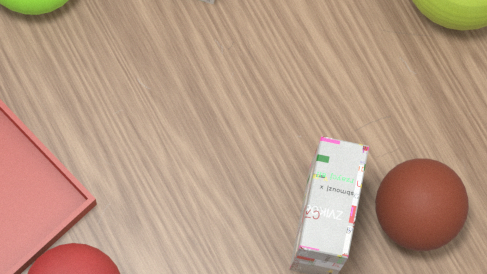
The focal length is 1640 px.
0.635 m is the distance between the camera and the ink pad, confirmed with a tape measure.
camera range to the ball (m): 0.972
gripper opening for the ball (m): 0.055
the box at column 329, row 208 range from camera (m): 0.942
